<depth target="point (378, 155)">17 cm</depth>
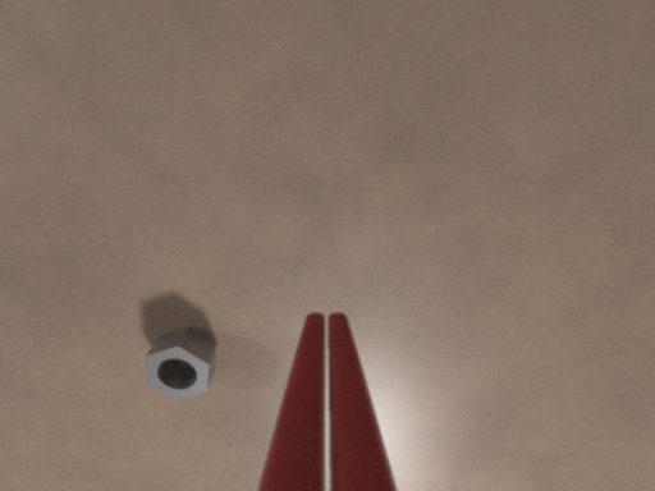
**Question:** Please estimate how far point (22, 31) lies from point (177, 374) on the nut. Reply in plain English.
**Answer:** Straight line: 17.1 cm.

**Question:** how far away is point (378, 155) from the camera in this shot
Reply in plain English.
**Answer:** Using the given value, 17 cm.

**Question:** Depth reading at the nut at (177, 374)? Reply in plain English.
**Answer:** 21.1 cm.

